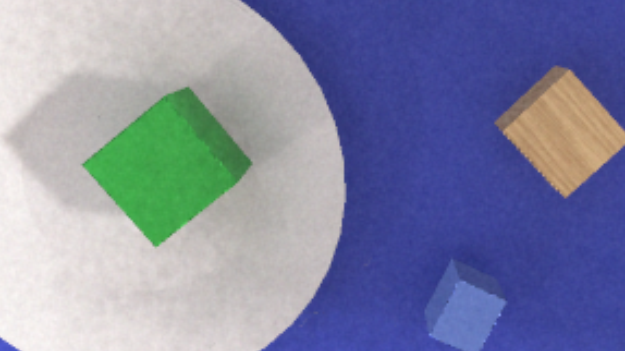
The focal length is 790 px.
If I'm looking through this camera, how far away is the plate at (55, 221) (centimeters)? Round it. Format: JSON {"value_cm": 37}
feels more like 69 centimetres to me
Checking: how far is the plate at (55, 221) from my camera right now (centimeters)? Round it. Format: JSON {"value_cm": 37}
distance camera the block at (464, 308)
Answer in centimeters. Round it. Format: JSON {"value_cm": 34}
